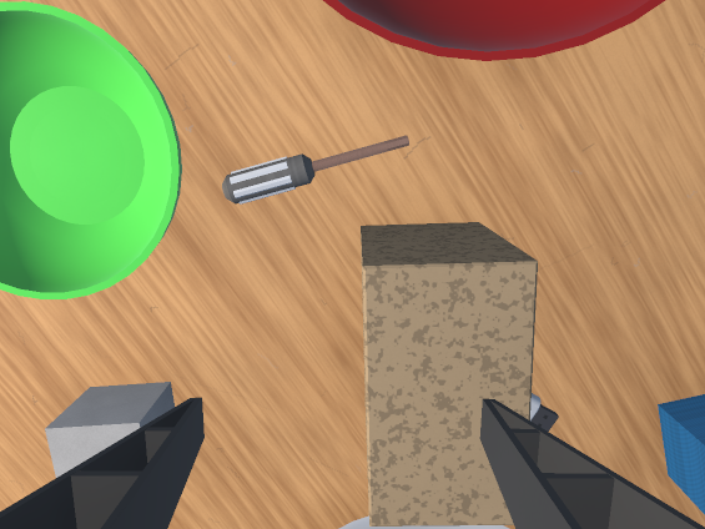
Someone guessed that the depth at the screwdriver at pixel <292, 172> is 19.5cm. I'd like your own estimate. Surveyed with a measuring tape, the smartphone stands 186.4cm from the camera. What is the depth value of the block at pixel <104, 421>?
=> 23.6cm.
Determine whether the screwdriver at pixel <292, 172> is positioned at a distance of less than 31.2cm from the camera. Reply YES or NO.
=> YES.
